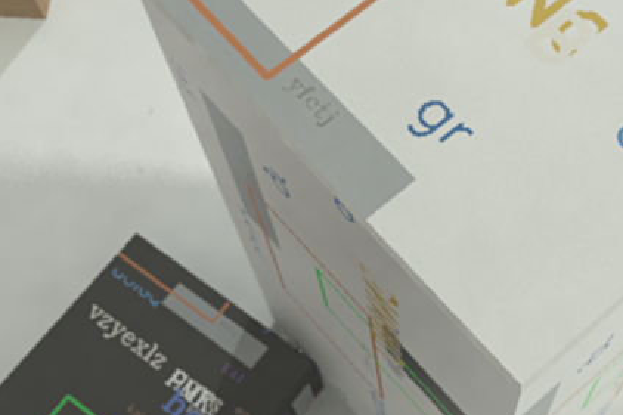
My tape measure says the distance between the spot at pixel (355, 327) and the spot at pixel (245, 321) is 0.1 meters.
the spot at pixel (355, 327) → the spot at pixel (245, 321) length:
0.1 meters
